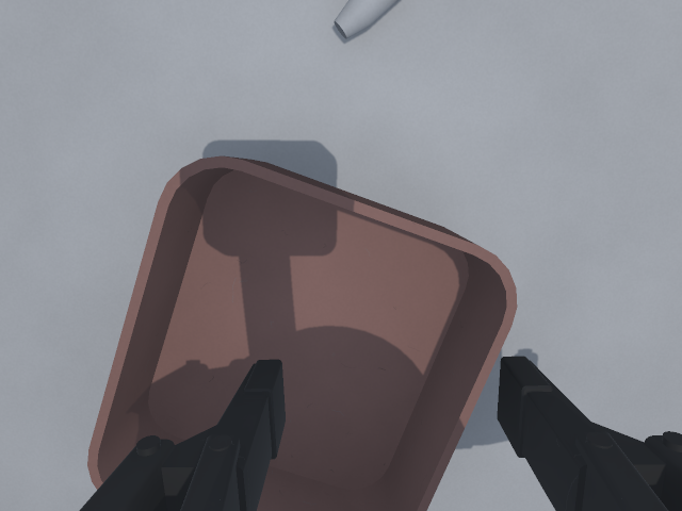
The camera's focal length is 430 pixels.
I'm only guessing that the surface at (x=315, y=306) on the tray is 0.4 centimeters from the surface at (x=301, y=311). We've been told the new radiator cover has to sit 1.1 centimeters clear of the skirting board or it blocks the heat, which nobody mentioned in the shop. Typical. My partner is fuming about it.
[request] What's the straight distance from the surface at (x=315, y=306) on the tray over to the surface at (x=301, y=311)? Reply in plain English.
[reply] Roughly 0.5 centimeters in a straight line.
